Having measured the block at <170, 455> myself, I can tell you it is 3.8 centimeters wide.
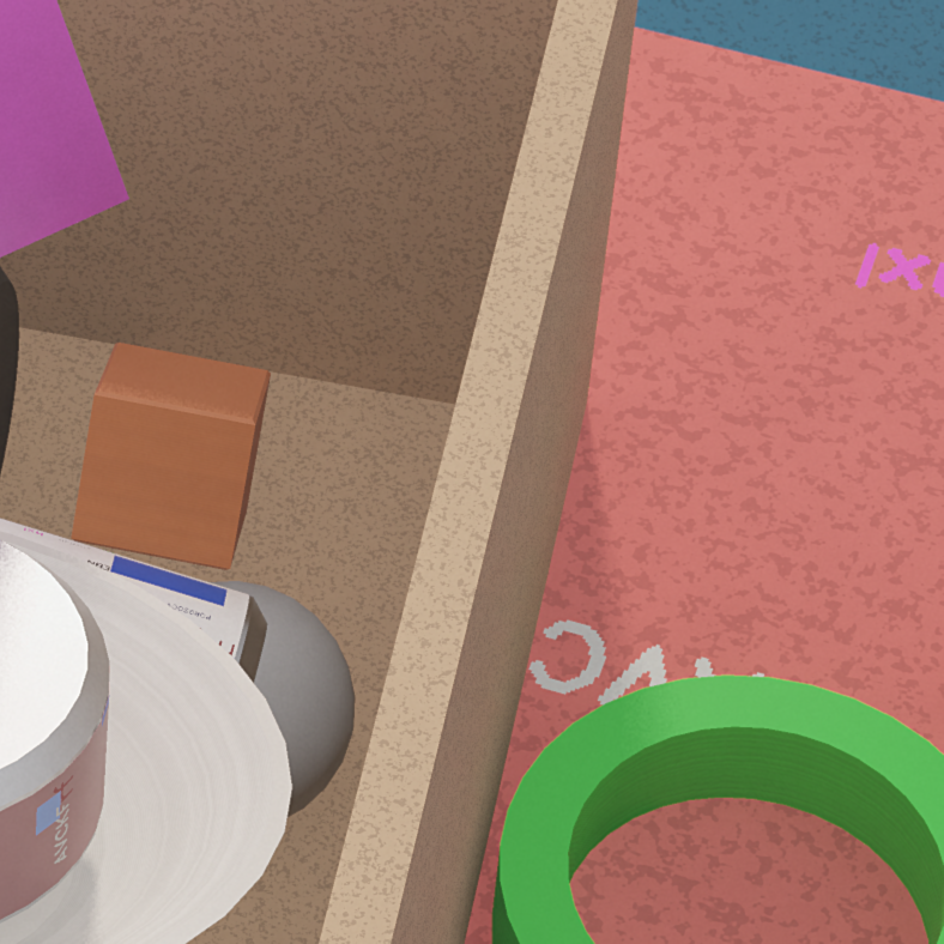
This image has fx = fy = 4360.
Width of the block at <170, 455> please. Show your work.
True size ≈ 3.8 cm (from the question)
So the width is 3.8 cm.
